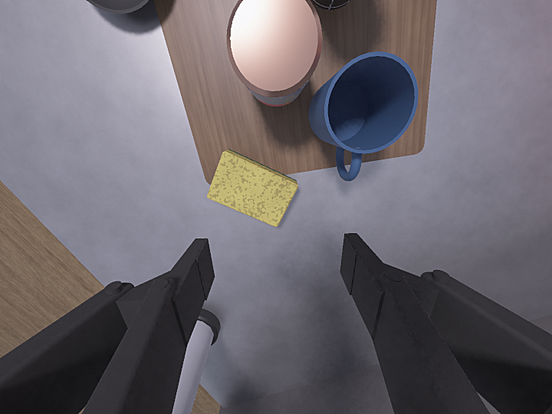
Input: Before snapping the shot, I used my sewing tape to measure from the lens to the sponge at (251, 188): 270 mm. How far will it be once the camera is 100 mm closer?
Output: 170 mm
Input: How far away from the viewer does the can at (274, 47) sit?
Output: 152 mm
